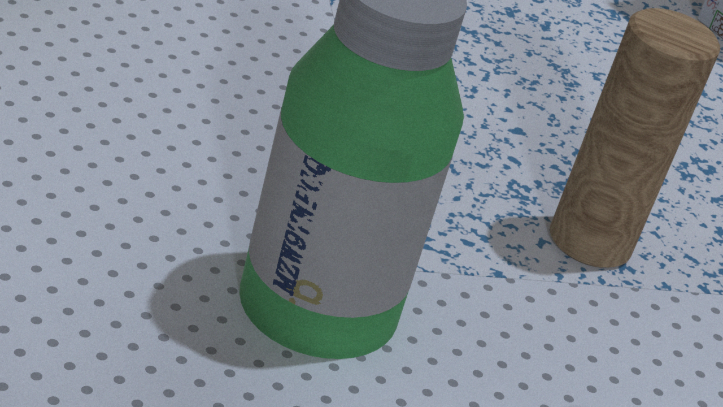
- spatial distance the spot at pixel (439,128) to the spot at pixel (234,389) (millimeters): 85
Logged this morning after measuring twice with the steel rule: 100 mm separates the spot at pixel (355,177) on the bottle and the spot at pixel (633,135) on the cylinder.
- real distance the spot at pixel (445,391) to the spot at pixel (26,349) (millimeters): 105
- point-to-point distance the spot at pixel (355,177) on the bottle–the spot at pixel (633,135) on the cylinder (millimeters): 100
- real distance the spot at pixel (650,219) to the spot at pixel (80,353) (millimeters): 192
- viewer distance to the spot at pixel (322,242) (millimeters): 352
